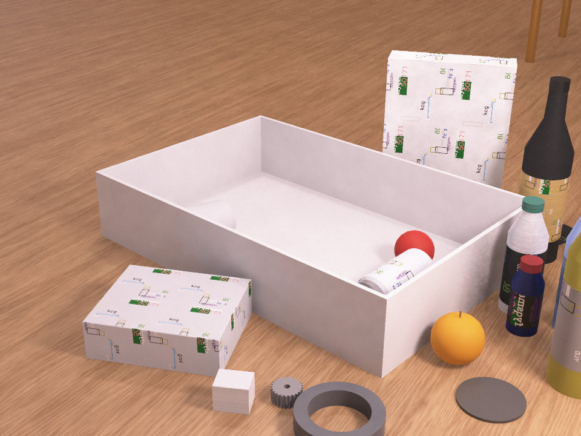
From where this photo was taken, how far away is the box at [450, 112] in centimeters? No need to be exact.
Somewhere near 140 centimeters.

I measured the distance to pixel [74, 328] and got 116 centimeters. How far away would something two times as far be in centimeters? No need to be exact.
Going by the figure you gave, it's 232 centimeters.

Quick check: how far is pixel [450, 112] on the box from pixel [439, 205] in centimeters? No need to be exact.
I get 16 centimeters.

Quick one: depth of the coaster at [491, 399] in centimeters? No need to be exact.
It's 102 centimeters away.

